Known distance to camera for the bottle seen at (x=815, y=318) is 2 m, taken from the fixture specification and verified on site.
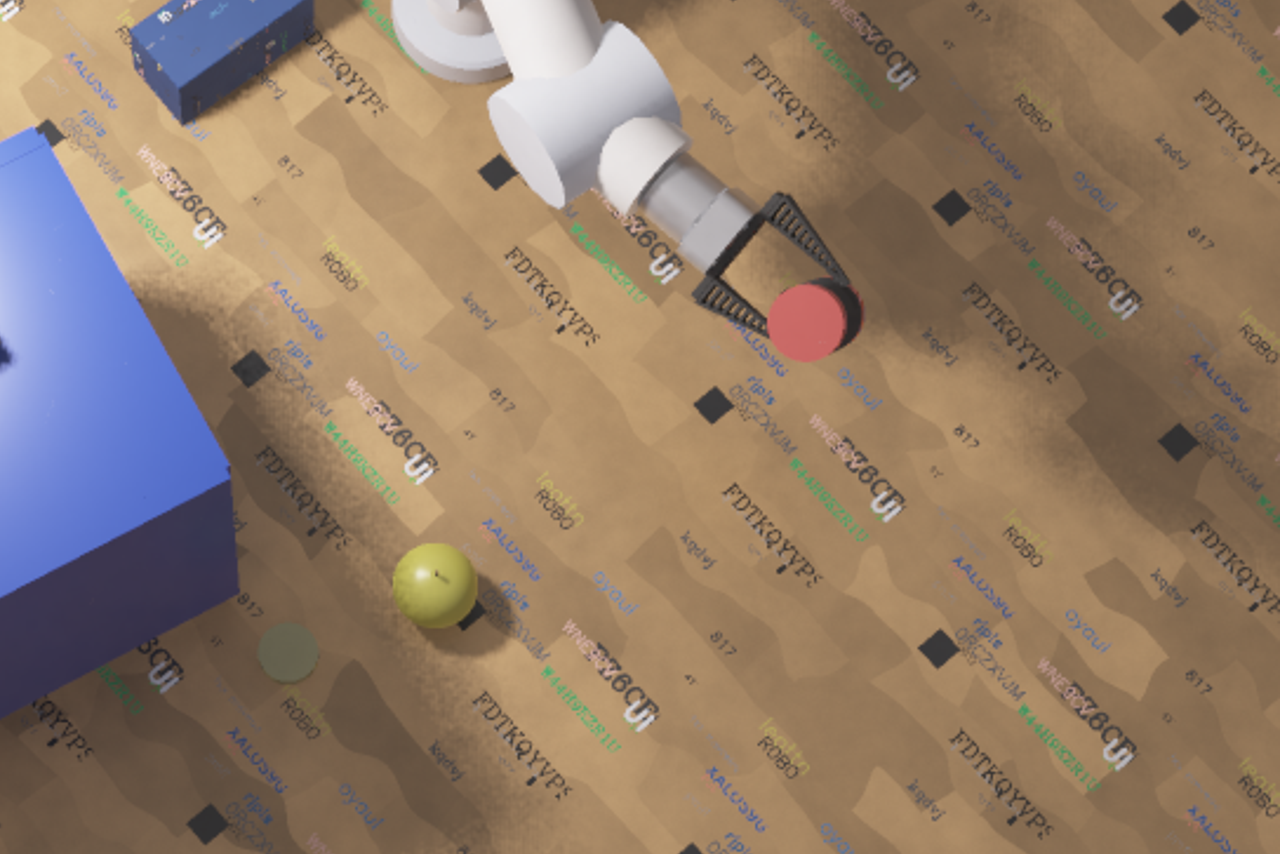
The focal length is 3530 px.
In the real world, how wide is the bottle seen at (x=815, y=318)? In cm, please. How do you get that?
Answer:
Distance = 200.0 cm, as given
Edge pixels: (798, 284), (832, 352)
Apparent size = √((832 − 798)² + (352 − 284)²) = 76 px
Actual size = distance × apparent size ÷ focal length = 200.0 × 76 ÷ 3530 = 4.3 cm
